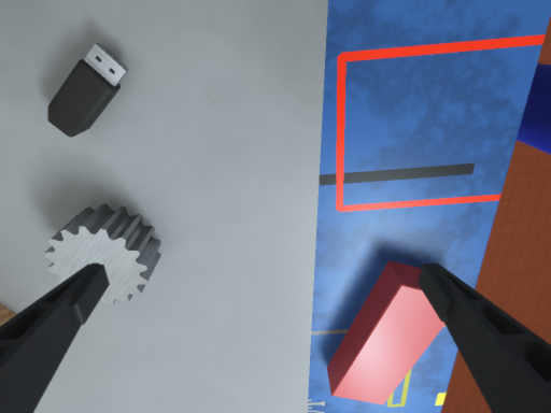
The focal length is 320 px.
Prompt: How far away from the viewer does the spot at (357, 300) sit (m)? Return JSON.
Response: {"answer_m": 0.2}

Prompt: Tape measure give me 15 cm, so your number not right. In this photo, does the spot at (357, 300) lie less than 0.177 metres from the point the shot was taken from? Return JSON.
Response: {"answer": true}

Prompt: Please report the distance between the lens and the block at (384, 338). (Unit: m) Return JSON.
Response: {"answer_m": 0.139}

